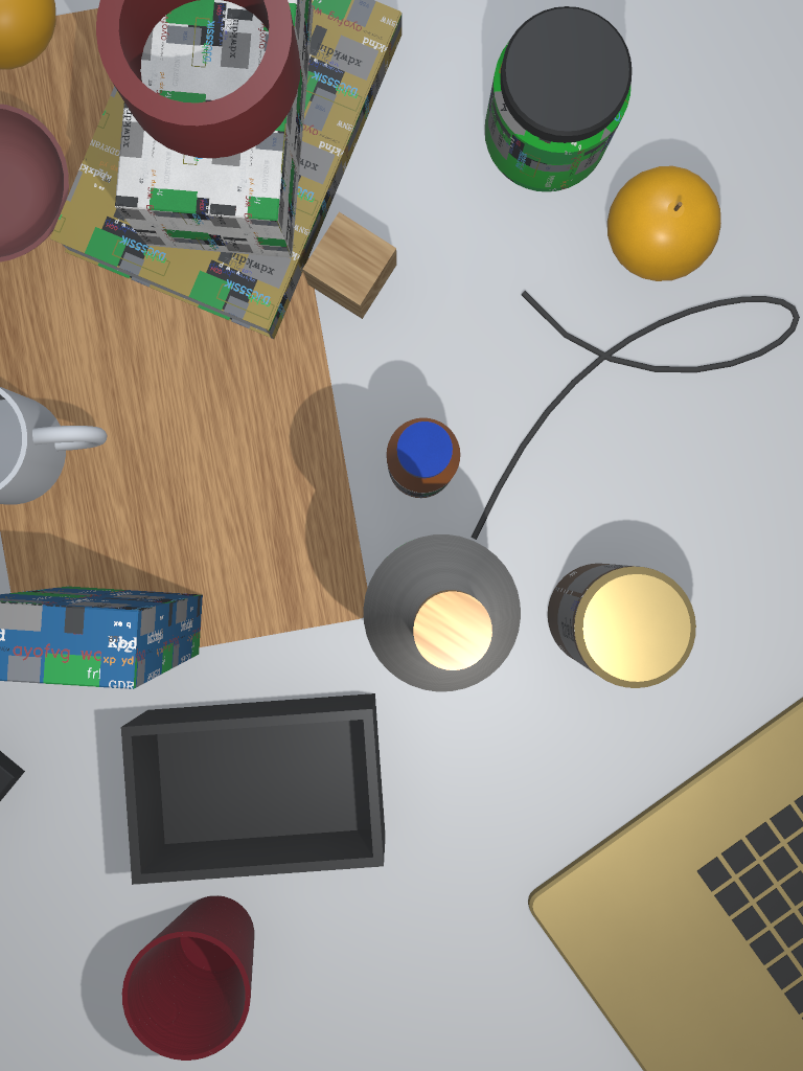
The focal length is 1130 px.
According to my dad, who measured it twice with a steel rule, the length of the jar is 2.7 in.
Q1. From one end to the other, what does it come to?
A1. You said it's 2.7 in.

